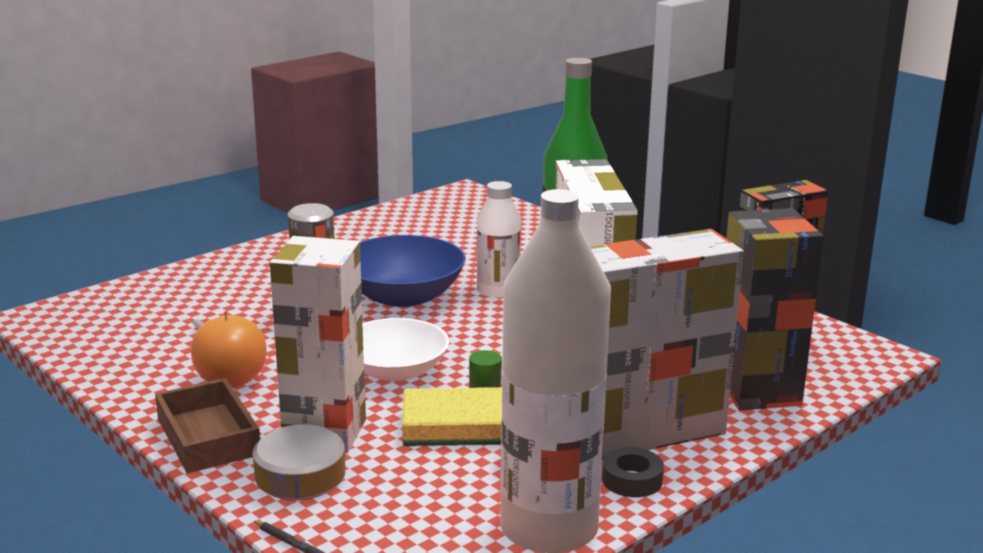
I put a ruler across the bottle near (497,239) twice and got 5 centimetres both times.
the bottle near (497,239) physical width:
5 centimetres
